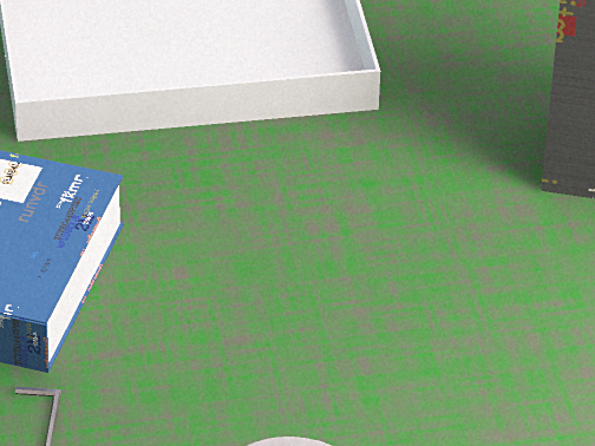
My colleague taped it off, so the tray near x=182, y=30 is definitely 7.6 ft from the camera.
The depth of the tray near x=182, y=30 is 7.6 ft.
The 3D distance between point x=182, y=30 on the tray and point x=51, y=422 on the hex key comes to 1.4 ft.
